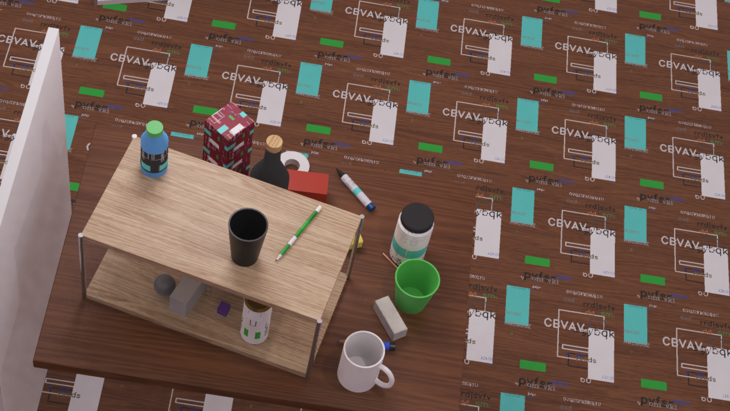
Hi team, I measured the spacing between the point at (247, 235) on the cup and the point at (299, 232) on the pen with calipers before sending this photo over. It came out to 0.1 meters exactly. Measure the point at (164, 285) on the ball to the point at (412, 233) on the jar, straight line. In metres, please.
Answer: 0.48 meters
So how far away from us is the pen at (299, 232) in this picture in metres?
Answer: 2.6 meters
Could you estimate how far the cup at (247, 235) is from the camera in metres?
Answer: 2.55 meters
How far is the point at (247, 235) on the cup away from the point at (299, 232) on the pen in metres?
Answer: 0.1 meters
